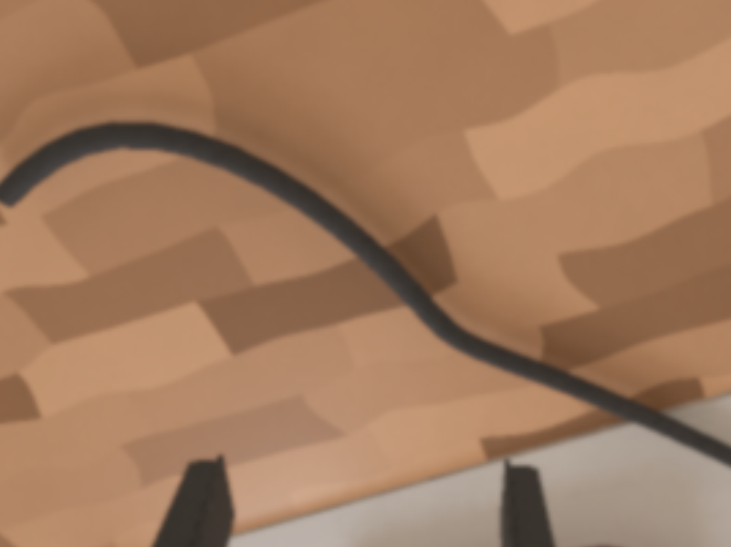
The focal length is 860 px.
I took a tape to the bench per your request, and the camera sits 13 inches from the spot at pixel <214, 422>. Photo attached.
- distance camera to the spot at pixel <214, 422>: 13 inches
